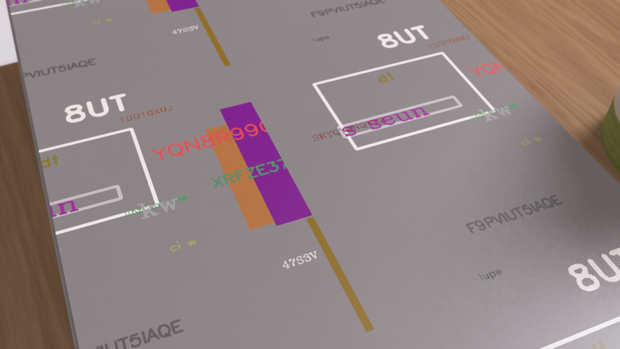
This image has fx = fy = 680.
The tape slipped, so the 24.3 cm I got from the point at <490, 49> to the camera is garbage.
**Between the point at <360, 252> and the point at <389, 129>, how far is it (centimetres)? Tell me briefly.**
About 4.7 cm apart.

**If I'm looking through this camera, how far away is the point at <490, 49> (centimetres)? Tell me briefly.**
Looks like 29 cm.

